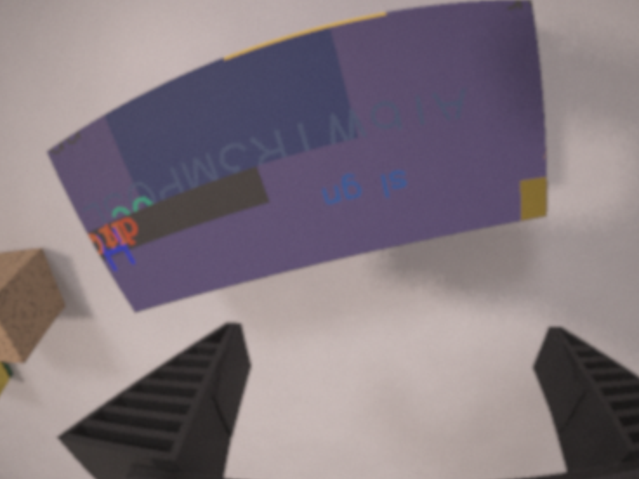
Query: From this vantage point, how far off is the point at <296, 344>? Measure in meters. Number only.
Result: 0.211
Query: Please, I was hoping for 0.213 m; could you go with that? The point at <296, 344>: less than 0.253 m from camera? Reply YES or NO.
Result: YES
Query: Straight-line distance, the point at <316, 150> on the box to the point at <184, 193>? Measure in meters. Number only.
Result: 0.041
